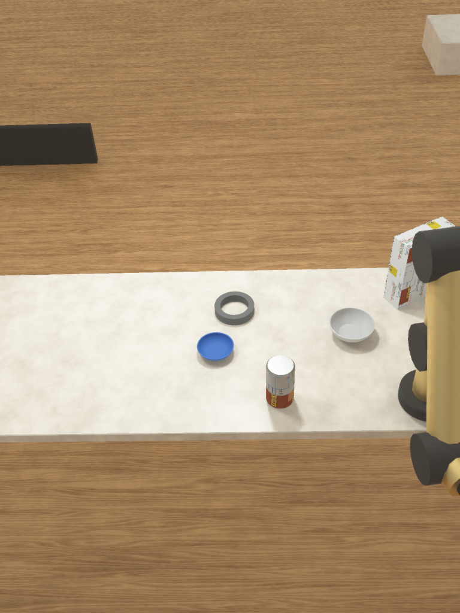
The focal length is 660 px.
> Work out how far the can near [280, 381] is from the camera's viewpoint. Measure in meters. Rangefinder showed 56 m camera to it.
It looks closer to 1.47 m, so I'd double-check that 56 m.
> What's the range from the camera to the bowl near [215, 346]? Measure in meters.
about 1.69 m
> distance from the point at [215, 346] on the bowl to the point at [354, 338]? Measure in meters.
about 0.36 m
